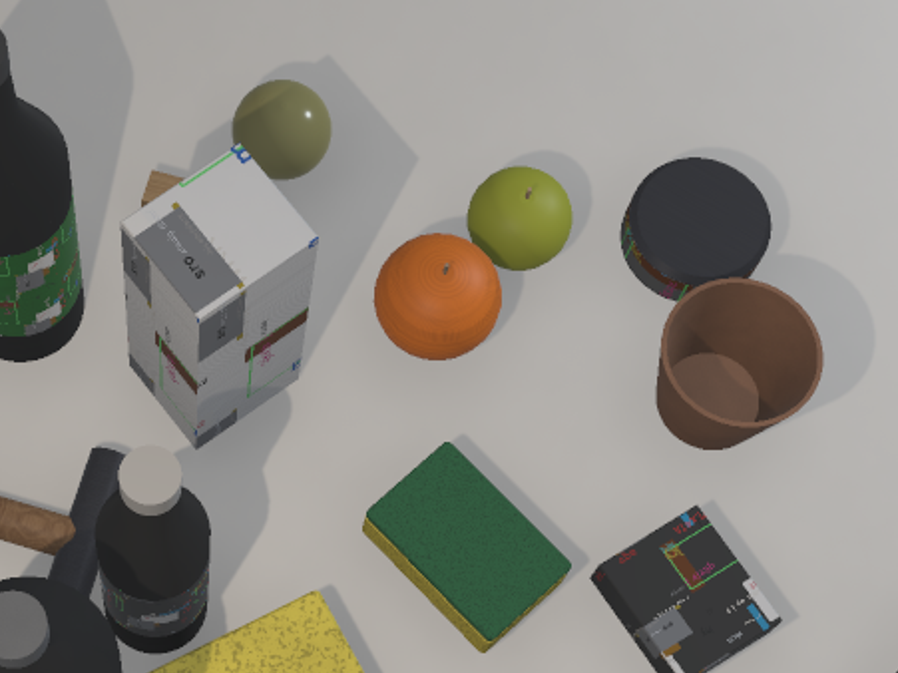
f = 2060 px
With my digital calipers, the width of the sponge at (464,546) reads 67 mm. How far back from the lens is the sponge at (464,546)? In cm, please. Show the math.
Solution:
Physical size ~ 6.7 cm (from the question)
Edge pixels: (421, 589), (508, 502)
Size in pixels = sqrt((508 - 421)**2 + (589 - 502)**2) = 123 px
Depth = focal length * physical size / size in pixels = 2060 * 6.7 / 123 = 112.2 cm
